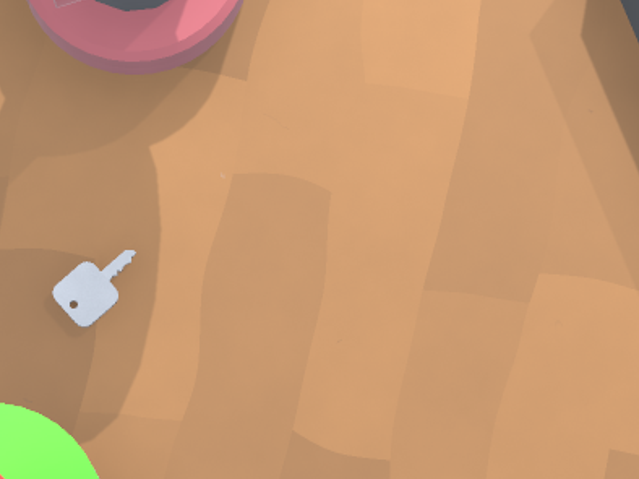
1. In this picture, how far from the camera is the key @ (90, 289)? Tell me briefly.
Estimated at 4 feet.
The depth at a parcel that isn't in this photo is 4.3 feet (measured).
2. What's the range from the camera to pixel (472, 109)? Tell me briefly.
Pixel (472, 109) sits about 4.1 feet away.
